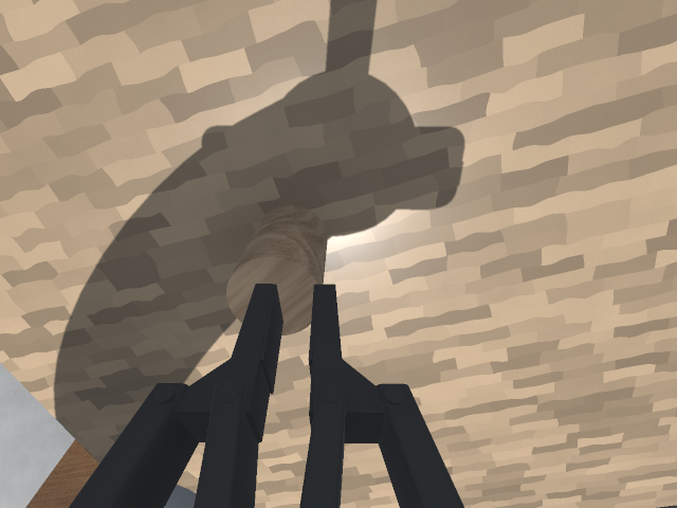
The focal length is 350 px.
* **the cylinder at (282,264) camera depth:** 12.6 centimeters
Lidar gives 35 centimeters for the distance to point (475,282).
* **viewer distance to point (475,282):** 35 centimeters
